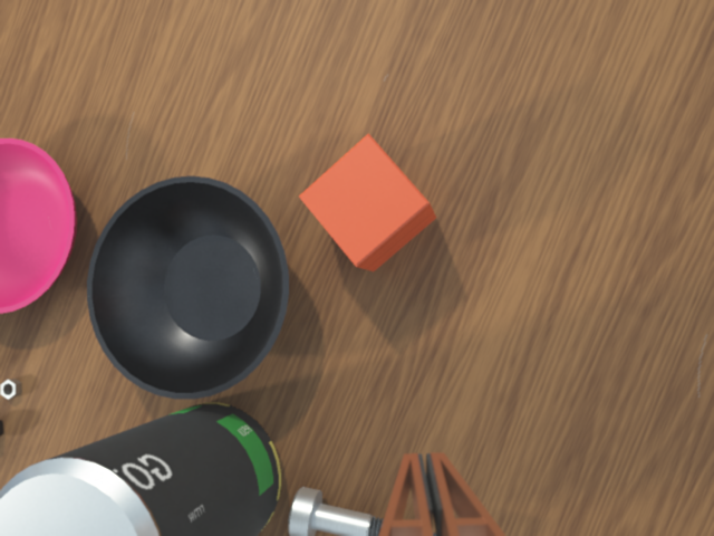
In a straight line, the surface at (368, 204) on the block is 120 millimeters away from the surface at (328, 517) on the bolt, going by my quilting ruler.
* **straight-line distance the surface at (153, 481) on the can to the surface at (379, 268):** 113 millimeters
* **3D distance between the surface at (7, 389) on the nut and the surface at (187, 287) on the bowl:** 106 millimeters
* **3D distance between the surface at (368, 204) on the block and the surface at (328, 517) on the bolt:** 120 millimeters
